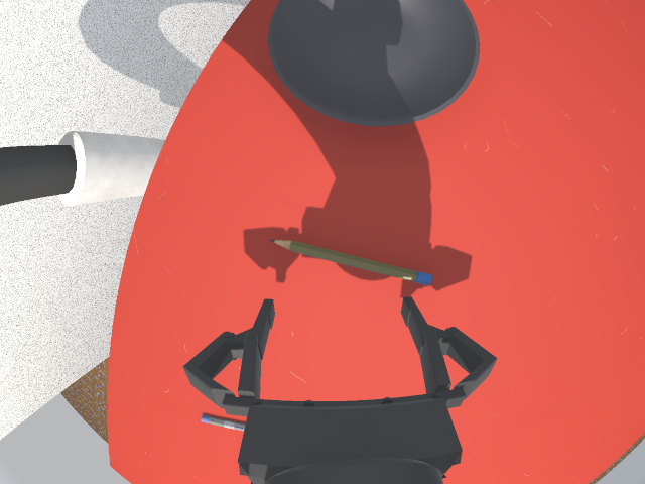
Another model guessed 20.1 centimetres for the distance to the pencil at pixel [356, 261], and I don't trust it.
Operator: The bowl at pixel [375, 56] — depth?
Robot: 16.4 centimetres
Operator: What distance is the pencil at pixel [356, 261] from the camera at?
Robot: 19.5 centimetres
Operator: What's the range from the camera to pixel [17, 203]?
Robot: 27 centimetres
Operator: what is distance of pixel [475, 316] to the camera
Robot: 19.5 centimetres
